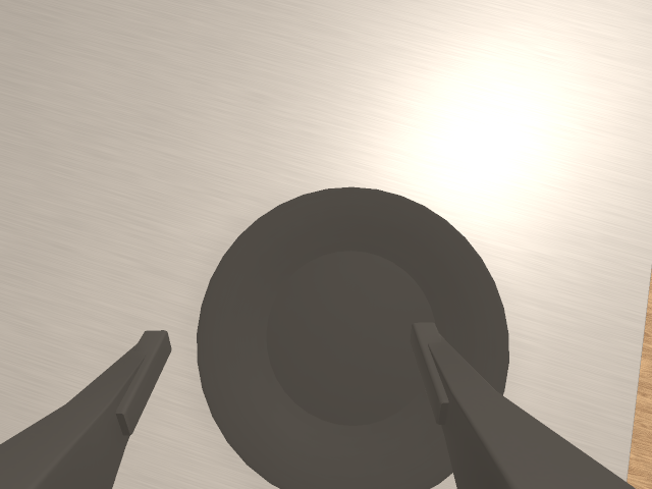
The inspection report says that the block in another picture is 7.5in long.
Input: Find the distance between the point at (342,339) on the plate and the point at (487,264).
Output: About 5.8in.
